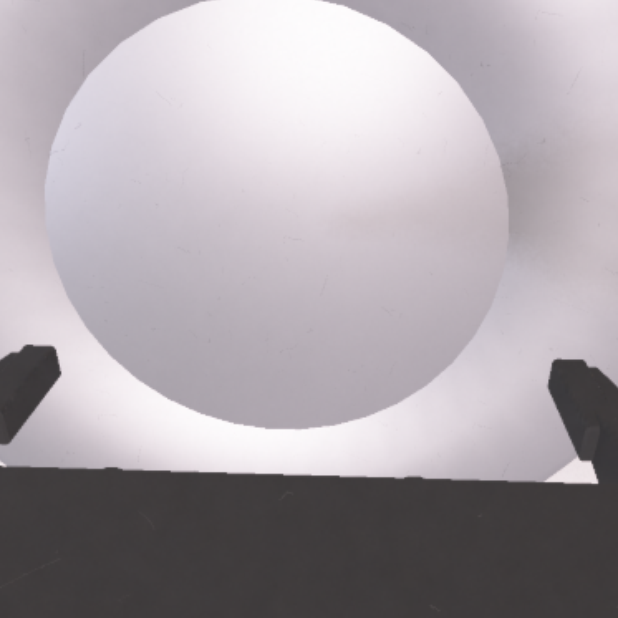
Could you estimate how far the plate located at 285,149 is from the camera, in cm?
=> 16.7 centimeters
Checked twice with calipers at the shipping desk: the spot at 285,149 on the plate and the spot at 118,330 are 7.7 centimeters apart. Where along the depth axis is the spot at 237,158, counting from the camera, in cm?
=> 17.2 centimeters
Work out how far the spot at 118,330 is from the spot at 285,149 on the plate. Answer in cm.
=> 7.7 centimeters
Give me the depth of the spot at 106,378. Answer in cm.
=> 20.6 centimeters
